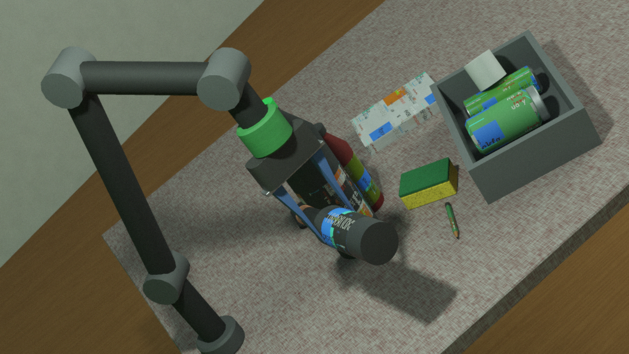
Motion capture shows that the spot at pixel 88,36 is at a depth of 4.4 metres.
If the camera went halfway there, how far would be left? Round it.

2.2 metres

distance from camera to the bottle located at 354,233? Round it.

~1.4 metres

